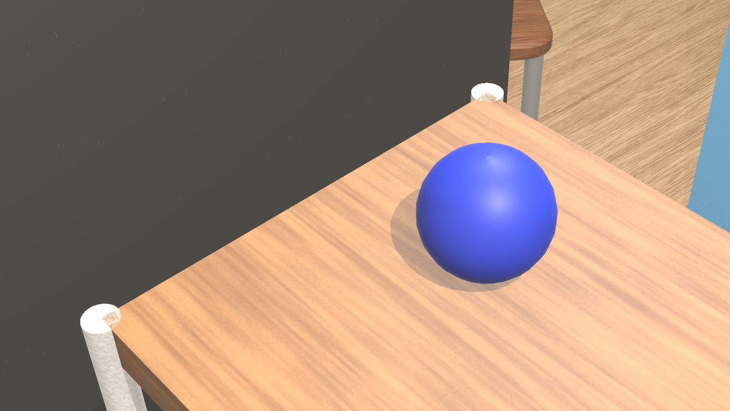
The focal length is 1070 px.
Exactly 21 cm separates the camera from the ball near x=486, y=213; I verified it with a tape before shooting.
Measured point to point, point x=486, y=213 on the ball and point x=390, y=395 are 4 cm apart.
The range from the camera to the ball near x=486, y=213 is 21 cm.
